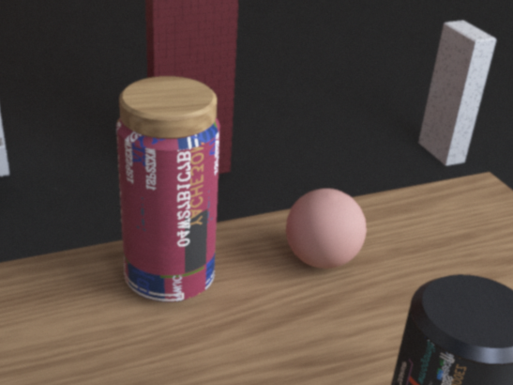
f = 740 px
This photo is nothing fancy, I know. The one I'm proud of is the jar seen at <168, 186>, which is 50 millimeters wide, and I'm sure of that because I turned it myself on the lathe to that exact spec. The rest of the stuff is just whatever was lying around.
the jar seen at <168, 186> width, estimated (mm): 50
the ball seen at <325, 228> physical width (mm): 45
